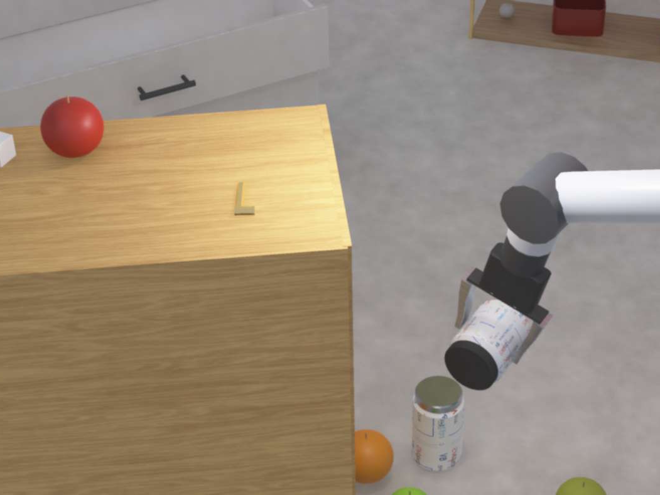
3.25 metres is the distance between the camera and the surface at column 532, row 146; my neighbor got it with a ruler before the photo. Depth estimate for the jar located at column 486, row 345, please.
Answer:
About 2.03 metres.
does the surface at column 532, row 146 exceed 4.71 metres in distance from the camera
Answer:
No.
